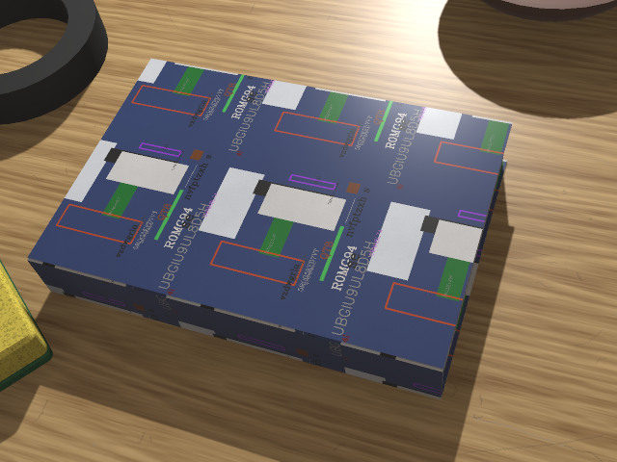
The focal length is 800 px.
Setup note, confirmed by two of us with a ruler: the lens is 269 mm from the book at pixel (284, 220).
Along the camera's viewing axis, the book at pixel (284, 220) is 269 mm out.
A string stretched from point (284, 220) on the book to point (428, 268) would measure 51 mm.
